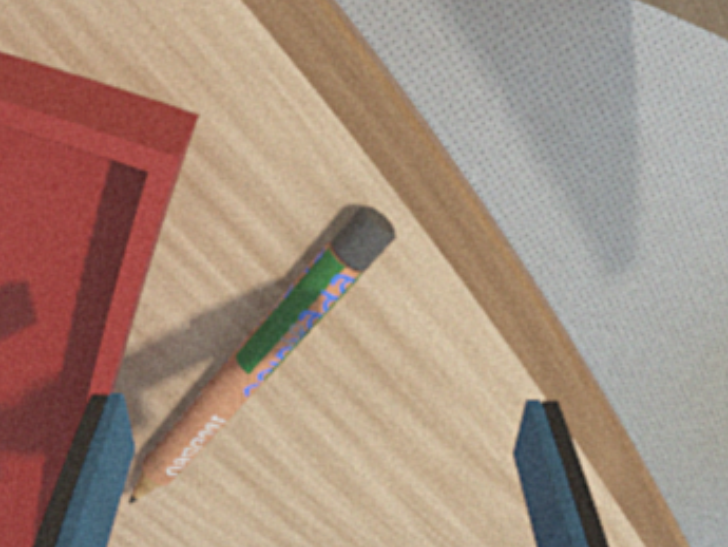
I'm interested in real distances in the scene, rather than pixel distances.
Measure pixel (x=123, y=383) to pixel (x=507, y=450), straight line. 12.3 cm
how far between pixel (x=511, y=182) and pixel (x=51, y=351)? 98.1 cm
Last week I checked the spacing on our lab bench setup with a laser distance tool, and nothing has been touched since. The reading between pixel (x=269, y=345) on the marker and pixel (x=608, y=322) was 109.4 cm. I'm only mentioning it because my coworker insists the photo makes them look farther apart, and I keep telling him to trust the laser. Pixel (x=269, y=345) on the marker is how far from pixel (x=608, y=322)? 109.4 cm
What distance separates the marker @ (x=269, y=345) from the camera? 16.5 cm
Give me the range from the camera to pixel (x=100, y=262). 15.9 cm
